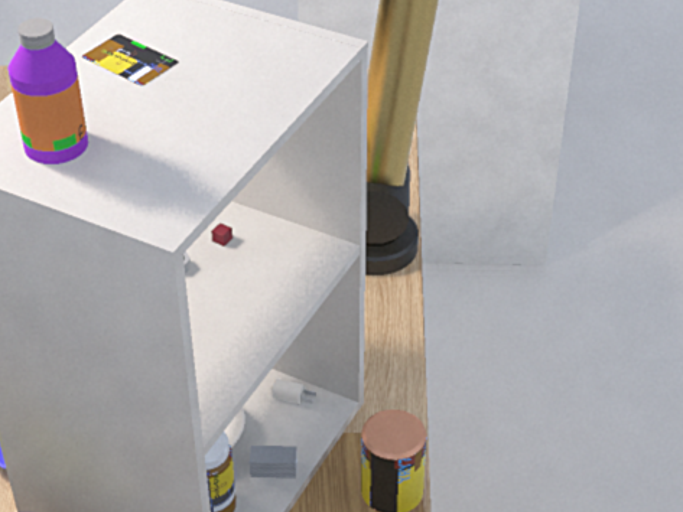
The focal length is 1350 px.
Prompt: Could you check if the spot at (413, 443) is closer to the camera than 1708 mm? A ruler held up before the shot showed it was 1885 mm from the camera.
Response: No

